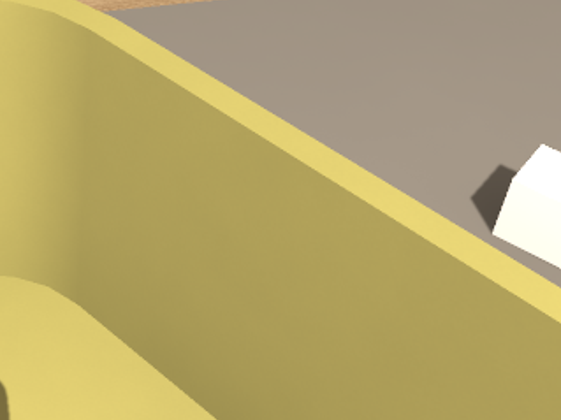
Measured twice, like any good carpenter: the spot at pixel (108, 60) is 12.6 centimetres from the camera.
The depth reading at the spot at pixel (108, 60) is 12.6 centimetres.
